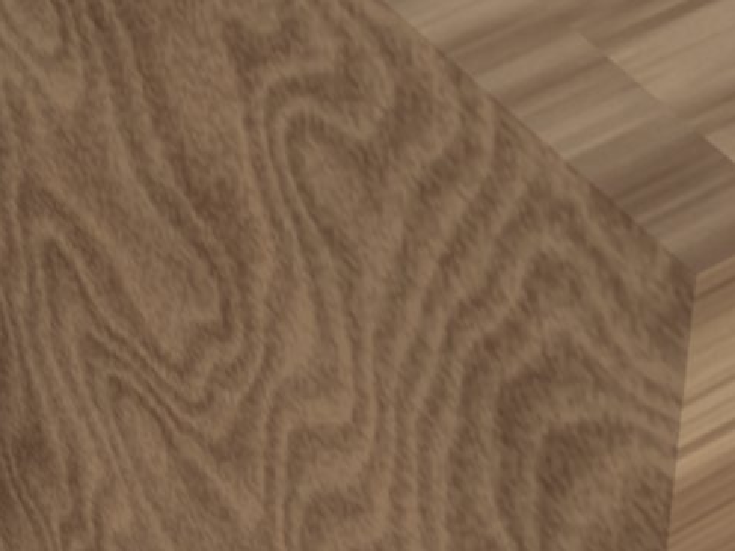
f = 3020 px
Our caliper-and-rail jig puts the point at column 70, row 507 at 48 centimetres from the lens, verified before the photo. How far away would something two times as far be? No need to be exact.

96 centimetres

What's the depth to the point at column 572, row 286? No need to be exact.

roughly 32 centimetres

